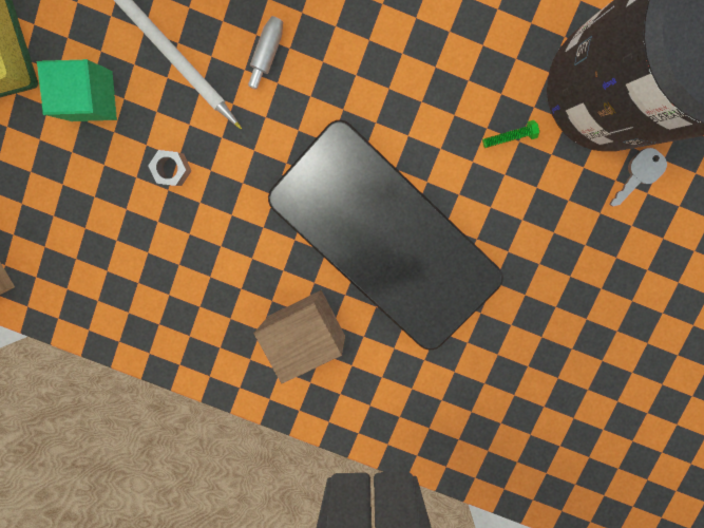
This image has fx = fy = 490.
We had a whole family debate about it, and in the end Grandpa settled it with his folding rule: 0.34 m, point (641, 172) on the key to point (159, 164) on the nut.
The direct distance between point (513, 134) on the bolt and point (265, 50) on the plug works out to 0.18 m.
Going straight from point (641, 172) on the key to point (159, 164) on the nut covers 0.34 m.
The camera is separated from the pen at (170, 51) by 0.34 m.
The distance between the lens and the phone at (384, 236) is 0.35 m.
